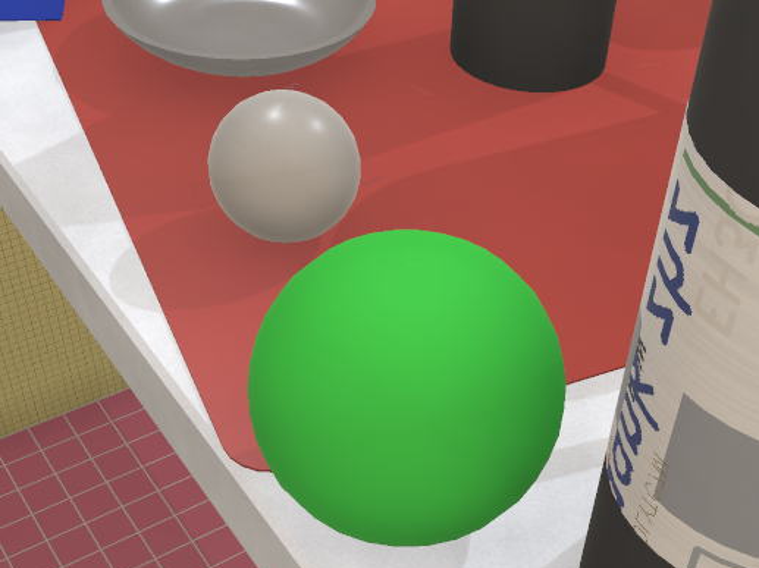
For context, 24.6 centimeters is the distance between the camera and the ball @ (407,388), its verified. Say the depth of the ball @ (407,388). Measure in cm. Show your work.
Distance ~ 24.6 cm, as given
So the depth is 24.6 cm.
